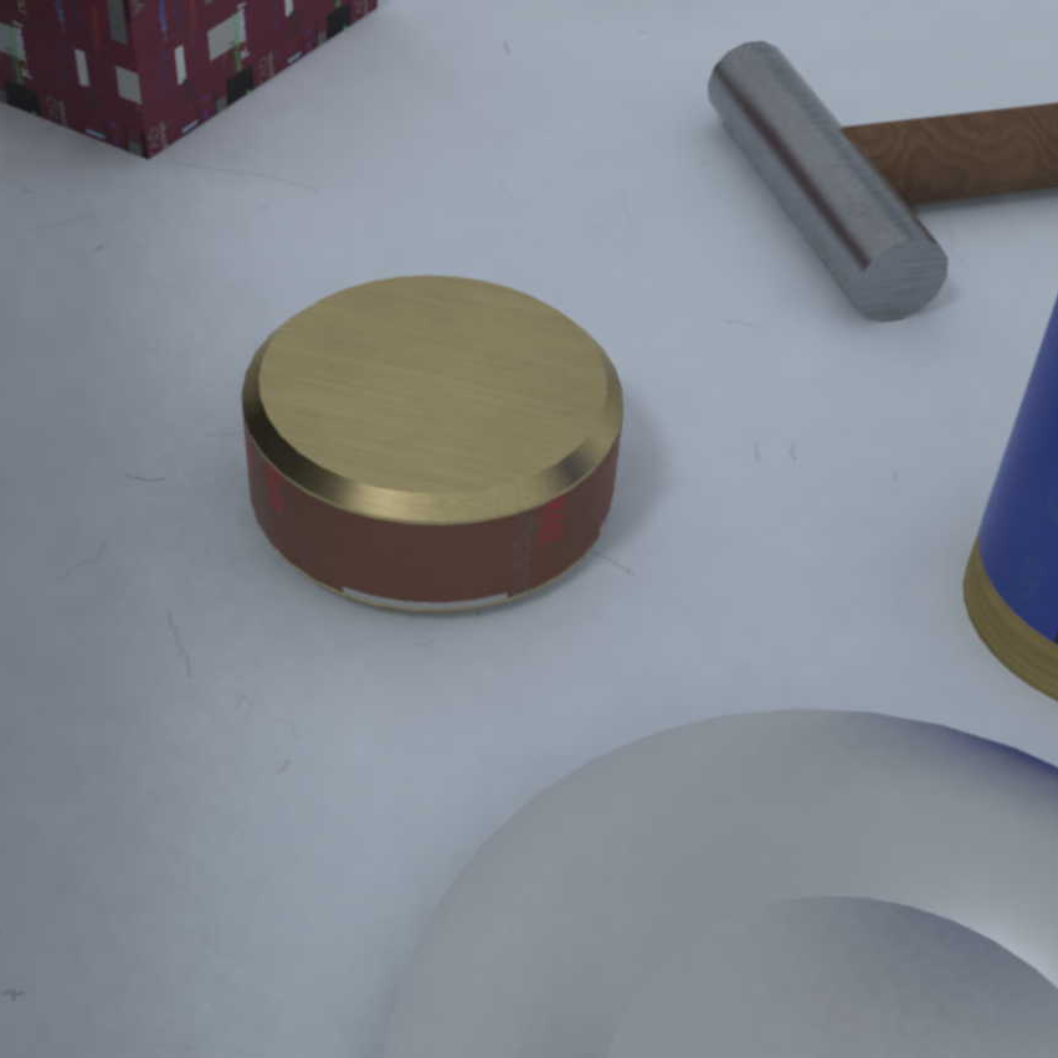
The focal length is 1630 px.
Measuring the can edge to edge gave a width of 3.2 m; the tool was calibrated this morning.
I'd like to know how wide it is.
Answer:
Roughly 3.2 in. The 3.2 m figure must have the wrong number or unit.
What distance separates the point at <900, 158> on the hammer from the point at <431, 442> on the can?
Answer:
7.7 in.
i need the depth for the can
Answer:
13.6 in.
